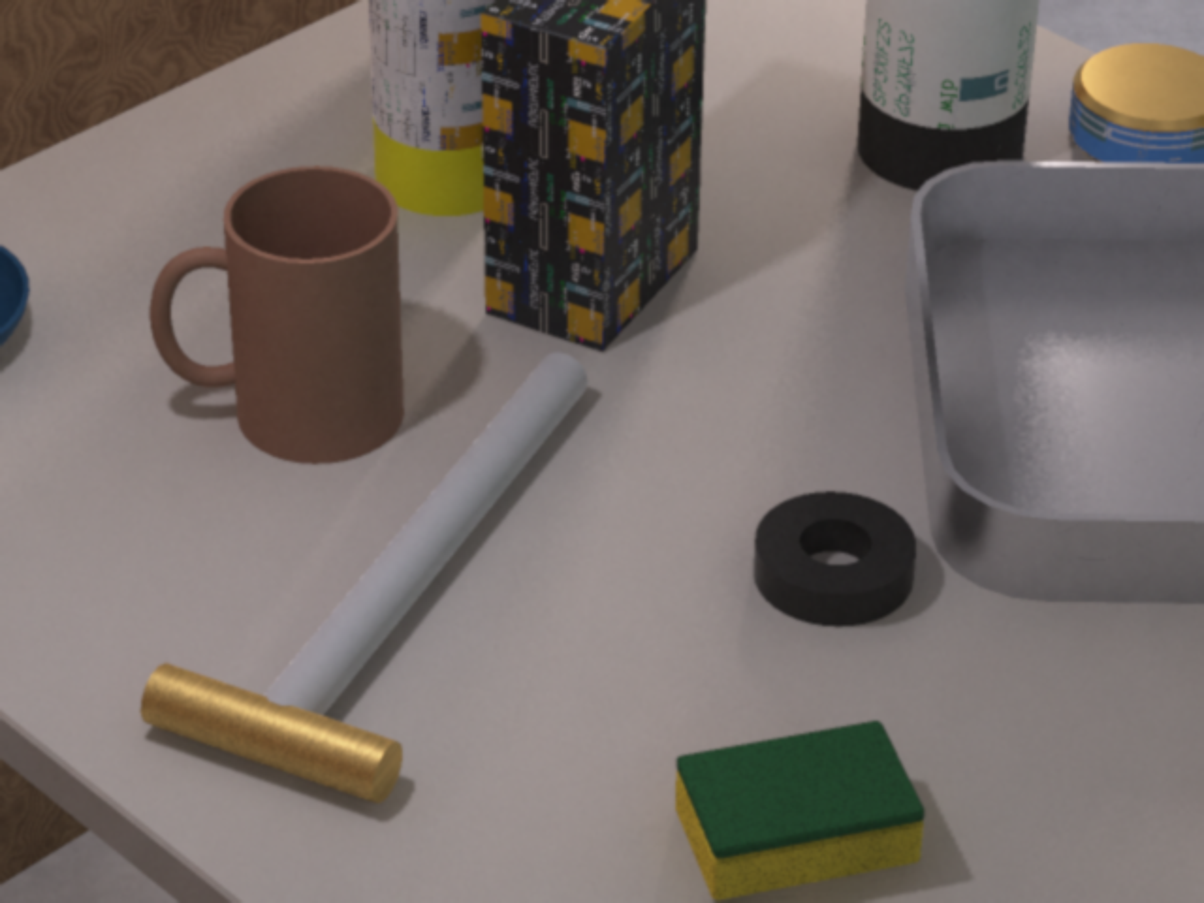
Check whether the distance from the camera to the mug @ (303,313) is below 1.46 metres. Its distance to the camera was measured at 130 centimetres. yes
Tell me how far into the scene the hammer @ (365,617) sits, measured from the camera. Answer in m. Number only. 1.24
